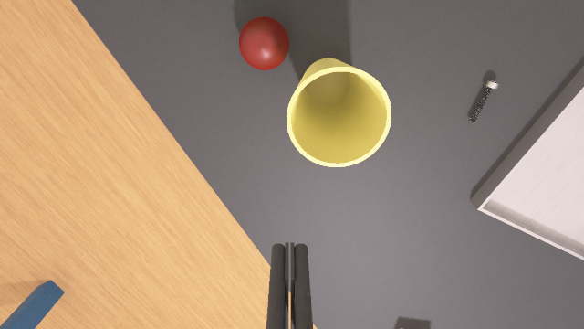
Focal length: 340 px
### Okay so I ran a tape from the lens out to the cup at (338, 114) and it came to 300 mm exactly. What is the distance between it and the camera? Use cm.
30 centimetres.

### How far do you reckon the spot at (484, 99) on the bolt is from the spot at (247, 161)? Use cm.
About 23.4 centimetres.

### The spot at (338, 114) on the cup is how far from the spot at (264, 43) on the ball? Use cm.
About 8.9 centimetres.

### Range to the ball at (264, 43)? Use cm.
About 26.2 centimetres.

